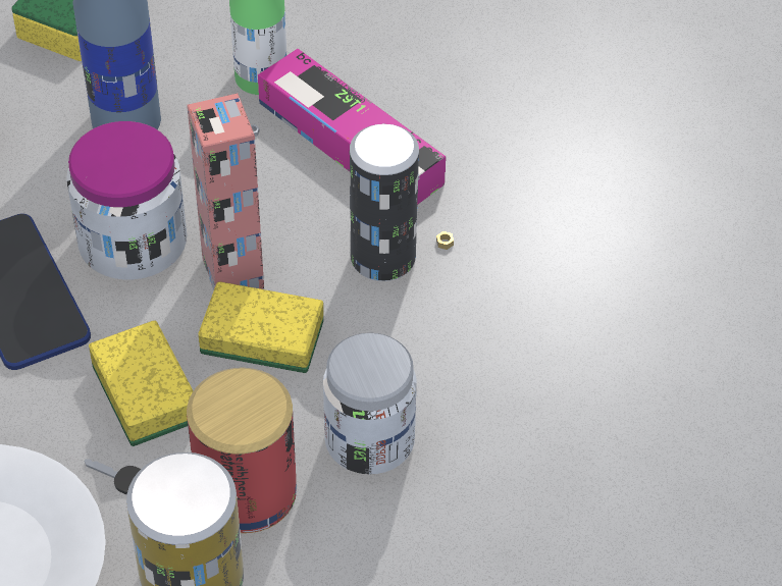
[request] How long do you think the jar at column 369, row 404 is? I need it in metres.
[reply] 0.11
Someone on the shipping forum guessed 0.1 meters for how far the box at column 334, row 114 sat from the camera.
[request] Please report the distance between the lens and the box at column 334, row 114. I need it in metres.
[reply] 1.64
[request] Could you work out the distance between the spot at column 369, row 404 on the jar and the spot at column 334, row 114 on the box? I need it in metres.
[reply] 0.35
